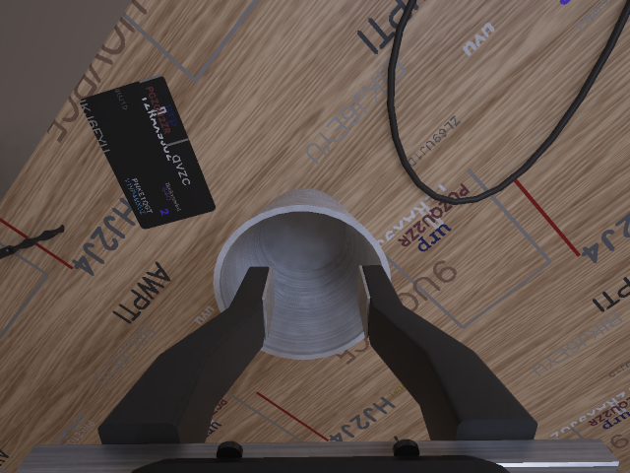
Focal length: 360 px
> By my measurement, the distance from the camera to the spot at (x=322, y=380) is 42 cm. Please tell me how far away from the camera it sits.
It's 42 cm away.
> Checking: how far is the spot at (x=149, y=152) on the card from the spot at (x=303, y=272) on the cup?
17.6 cm
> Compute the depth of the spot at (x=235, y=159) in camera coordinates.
That's 32.1 cm.
